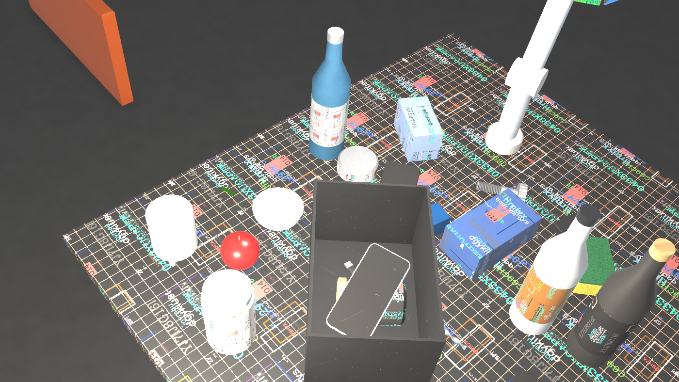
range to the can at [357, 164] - 1358 millimeters
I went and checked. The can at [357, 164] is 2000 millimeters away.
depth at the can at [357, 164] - 2000 millimeters
